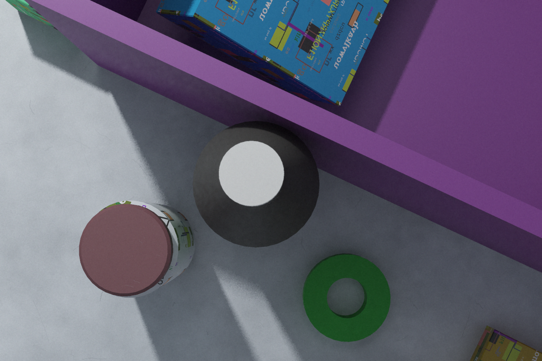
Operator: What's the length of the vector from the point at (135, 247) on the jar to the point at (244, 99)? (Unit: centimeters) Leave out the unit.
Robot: 13.3
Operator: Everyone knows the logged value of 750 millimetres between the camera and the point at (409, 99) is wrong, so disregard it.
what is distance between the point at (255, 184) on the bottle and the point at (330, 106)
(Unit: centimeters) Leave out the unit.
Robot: 31.3
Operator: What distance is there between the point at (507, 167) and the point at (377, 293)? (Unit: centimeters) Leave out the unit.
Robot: 15.1
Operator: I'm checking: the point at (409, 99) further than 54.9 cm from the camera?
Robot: Yep
